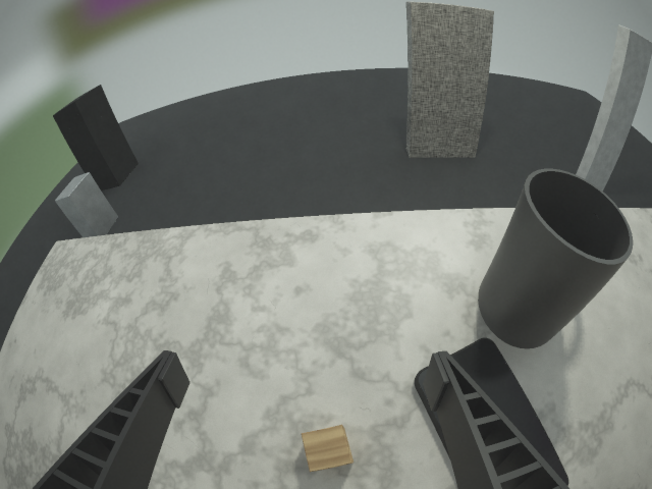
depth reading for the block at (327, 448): 13.6 cm
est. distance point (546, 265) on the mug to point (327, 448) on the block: 15.9 cm
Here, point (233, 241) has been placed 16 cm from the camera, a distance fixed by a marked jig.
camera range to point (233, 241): 16 cm
